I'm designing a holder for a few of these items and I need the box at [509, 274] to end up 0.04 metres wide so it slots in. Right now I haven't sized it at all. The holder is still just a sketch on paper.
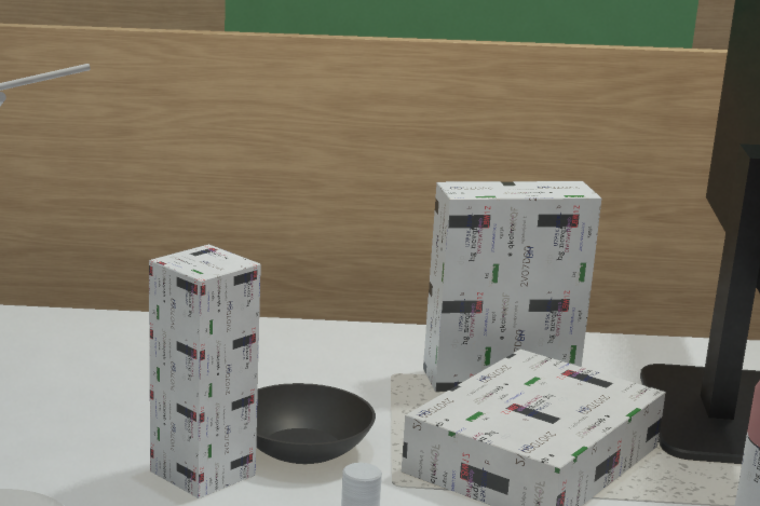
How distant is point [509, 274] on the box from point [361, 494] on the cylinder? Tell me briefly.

Straight line: 0.35 metres.

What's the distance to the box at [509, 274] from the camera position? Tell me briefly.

Somewhere near 1.46 metres.

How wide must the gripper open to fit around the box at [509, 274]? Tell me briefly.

Probably around 0.17 metres.

